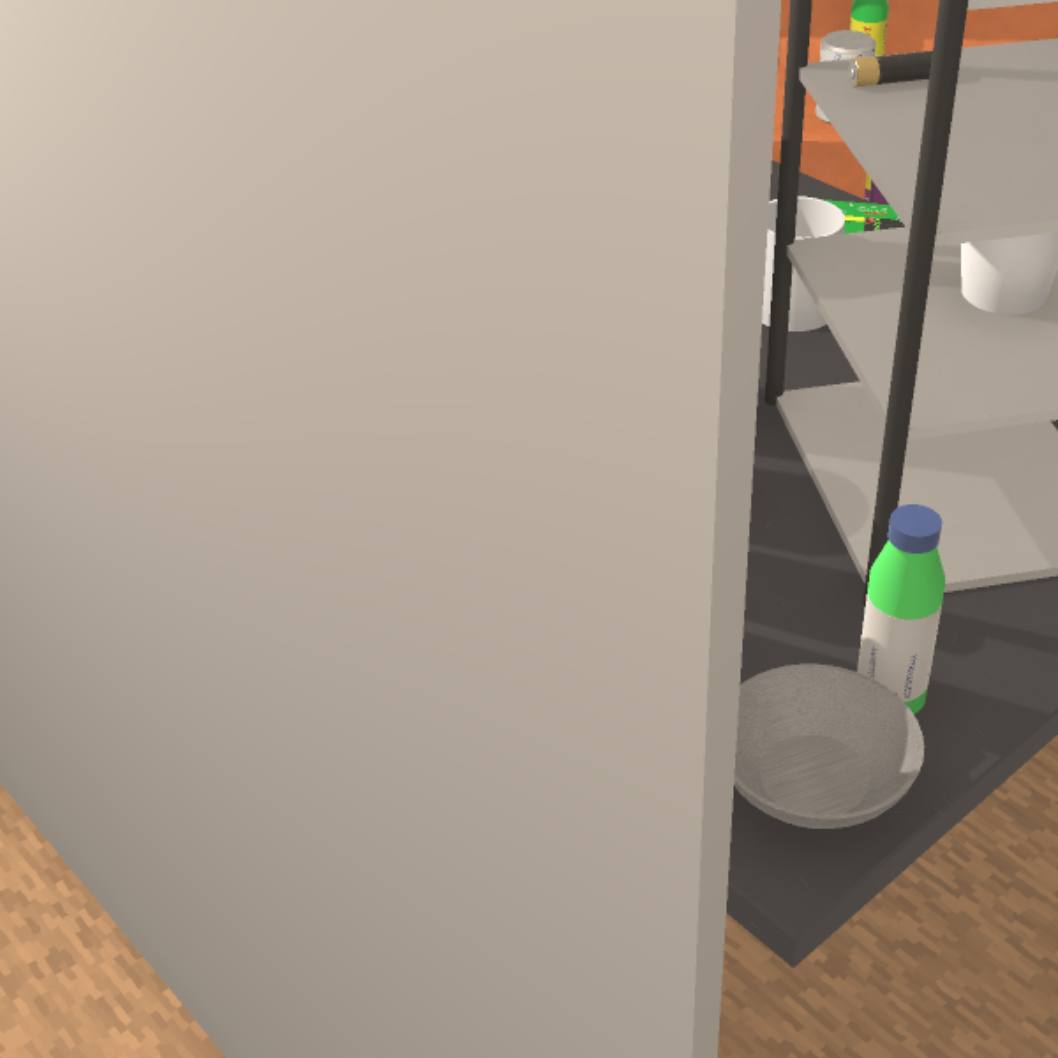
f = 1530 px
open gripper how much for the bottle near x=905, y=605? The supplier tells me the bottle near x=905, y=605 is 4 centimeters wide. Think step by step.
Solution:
True size ≈ 4.0 cm (given)
Answer: 4.0 cm
